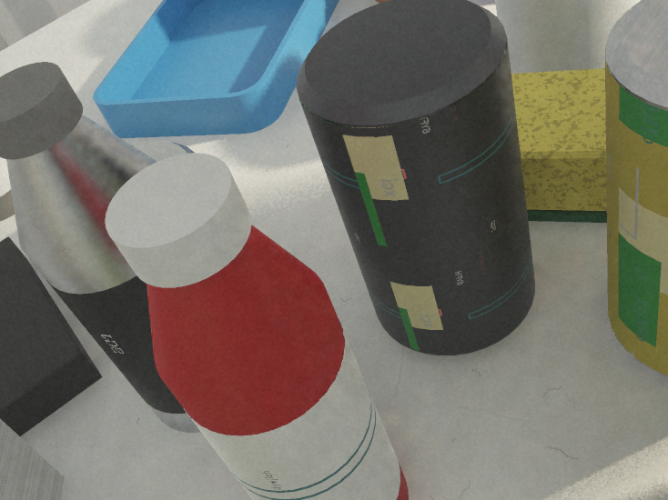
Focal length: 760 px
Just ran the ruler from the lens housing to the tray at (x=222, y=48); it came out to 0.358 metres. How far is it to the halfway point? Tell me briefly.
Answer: That would be 0.179 metres.
